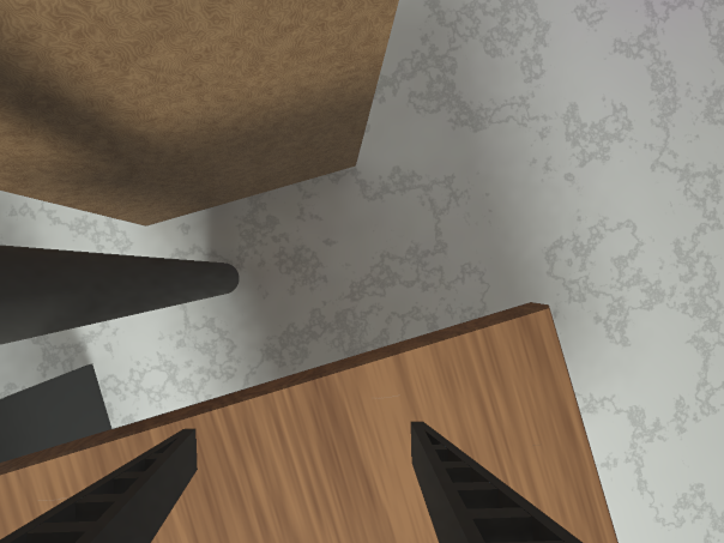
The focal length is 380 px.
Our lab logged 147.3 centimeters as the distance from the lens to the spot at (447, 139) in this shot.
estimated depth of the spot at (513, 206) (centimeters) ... 149.6
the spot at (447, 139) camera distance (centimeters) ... 147.3
